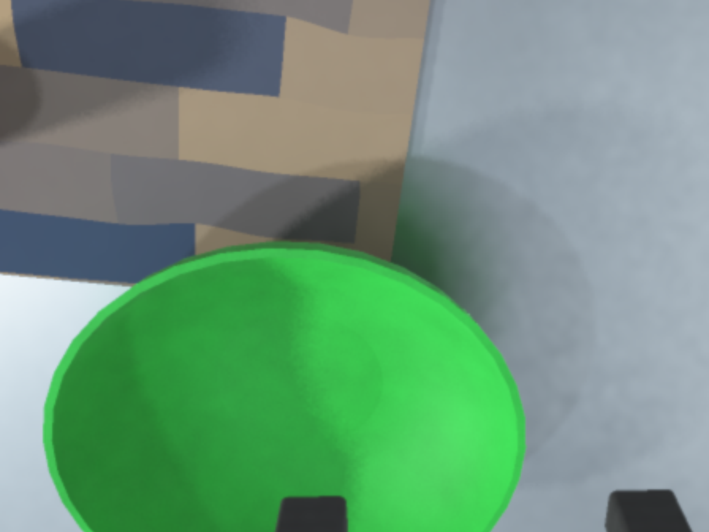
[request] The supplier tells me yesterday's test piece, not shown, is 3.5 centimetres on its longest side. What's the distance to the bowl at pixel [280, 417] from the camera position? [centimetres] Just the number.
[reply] 30
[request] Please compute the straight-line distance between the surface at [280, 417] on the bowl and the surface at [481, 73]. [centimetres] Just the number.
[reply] 16
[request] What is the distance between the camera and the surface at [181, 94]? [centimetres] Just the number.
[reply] 24
